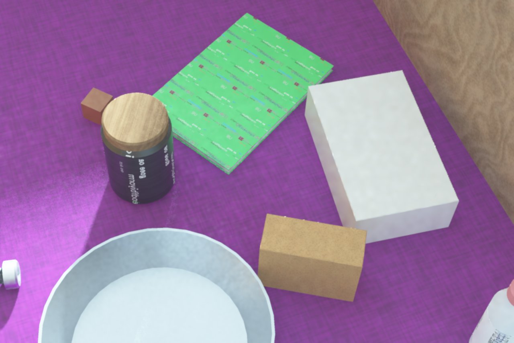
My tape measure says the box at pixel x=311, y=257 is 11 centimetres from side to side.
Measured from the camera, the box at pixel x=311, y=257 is 94.8 centimetres away.
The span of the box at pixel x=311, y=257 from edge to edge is 11 centimetres.
